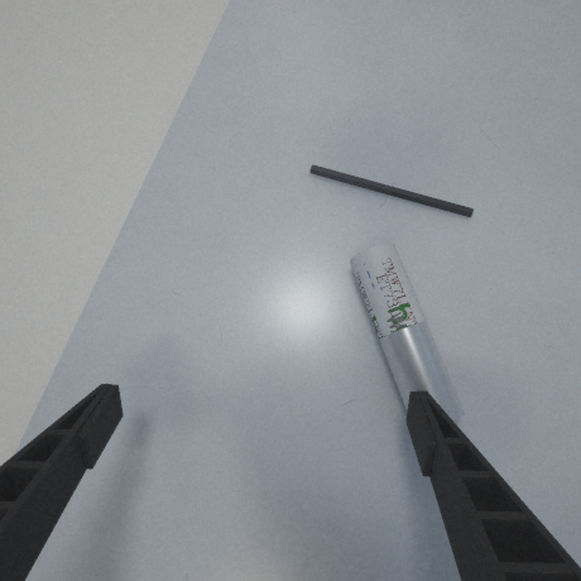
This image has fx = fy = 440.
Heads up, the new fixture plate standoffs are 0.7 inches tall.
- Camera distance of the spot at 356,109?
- That's 7.6 inches.
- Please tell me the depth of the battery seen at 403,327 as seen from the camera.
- Approximately 6 inches.
